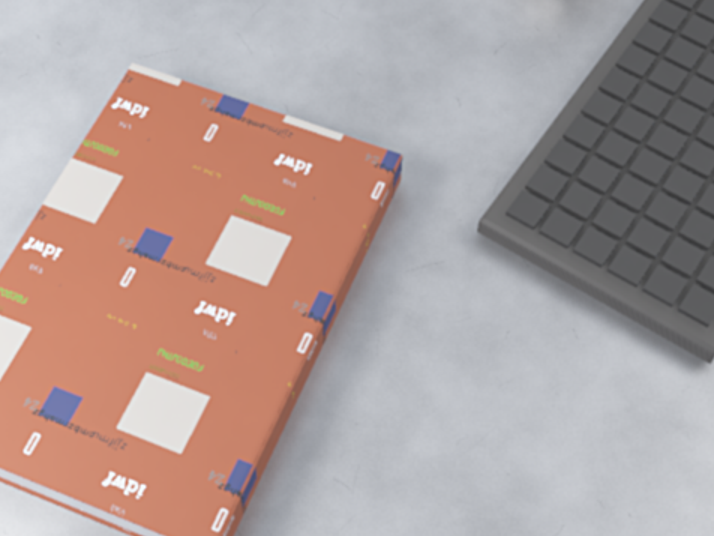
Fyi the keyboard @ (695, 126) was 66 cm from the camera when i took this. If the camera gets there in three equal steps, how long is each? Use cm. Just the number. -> 22
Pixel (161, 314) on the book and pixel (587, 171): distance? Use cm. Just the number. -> 22.3
